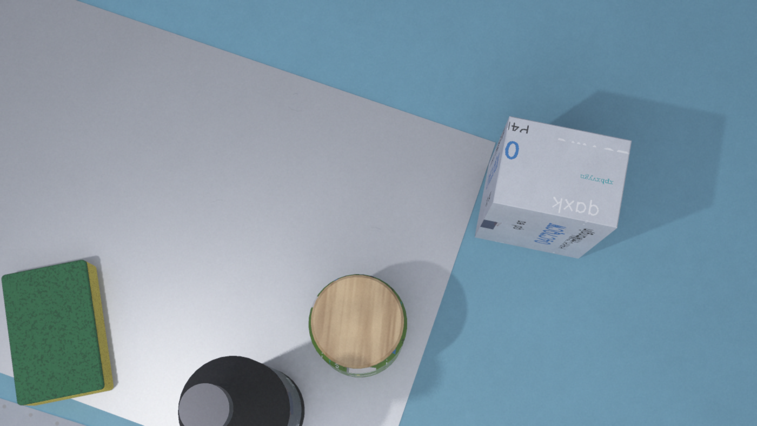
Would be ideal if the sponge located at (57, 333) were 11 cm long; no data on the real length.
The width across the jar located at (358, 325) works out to 8 cm.
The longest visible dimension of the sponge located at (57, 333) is 12 cm.
